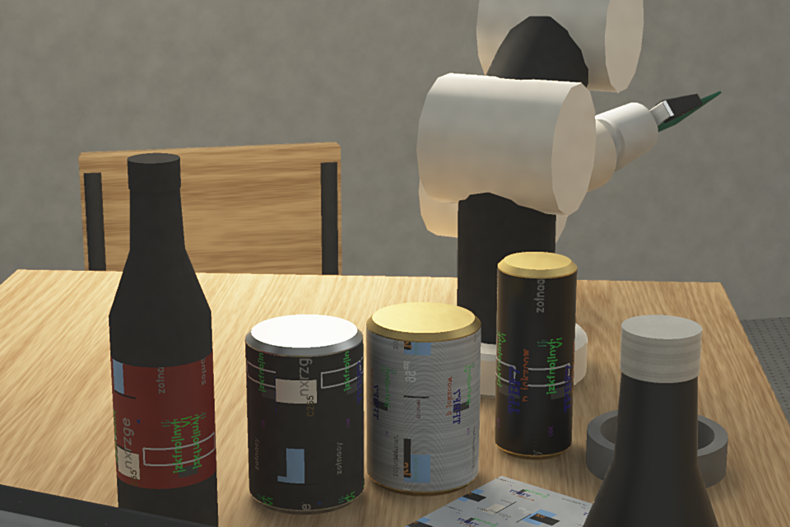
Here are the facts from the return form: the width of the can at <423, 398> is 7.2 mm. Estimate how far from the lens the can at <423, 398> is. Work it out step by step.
7.2 mm can't be right, so I'll go by the picture.
True size ≈ 7.2 cm
Opposite edges: (366, 399), (479, 399)
Size in pixels = 479 - 366 = 113 px
Focal length ≈ 1560 px
Distance = focal length · true size / size in pixels = 1560 · 7.2 / 113 = 99.4 cm
